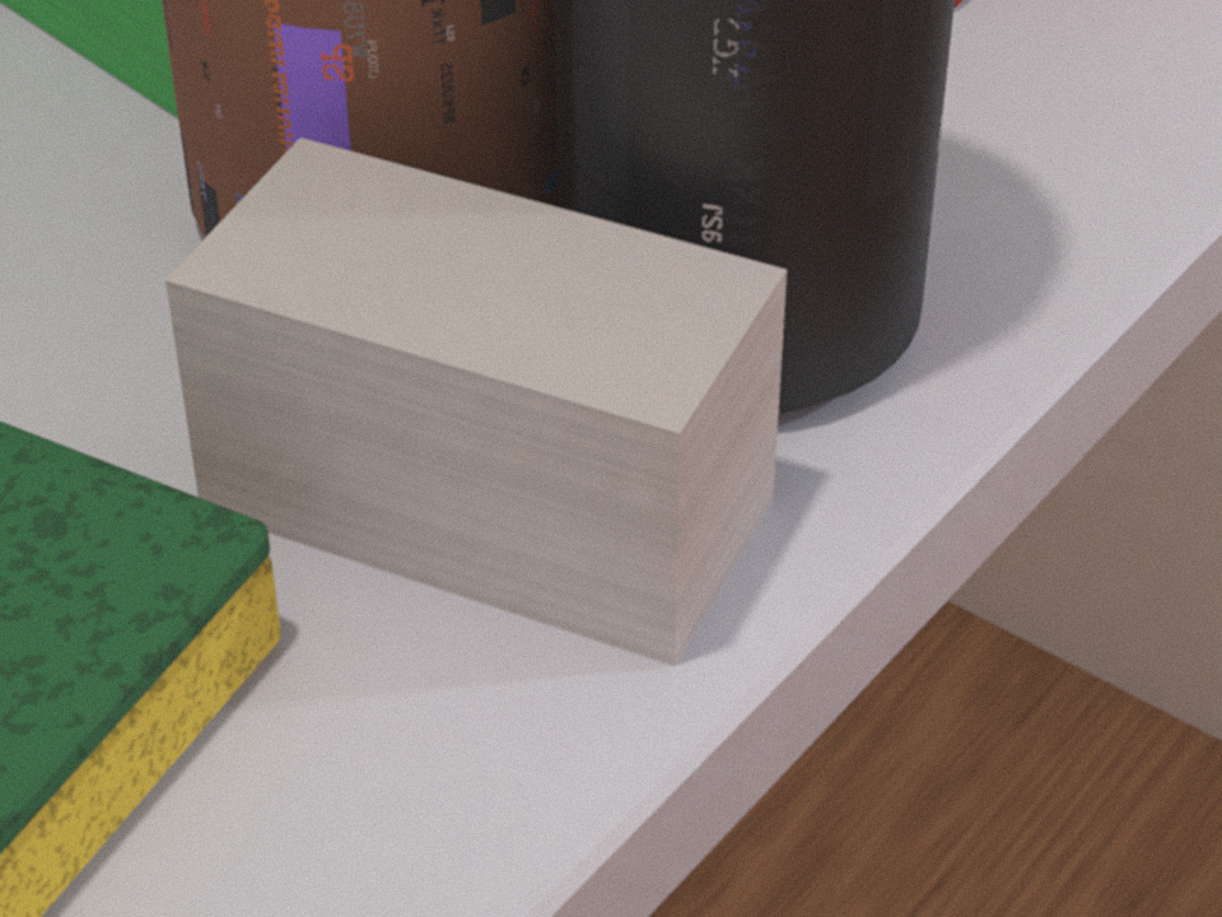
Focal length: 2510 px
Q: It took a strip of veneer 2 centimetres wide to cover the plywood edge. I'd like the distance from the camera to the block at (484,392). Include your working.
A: Real span ≈ 10.6 cm
Opposite edges: (171, 316), (772, 479)
Apparent span = √((772 - 171)² + (479 - 316)²) = 623 px
Distance from the camera = focal length × real span / apparent span = 2510 × 10.6 / 623 = 42.7 cm
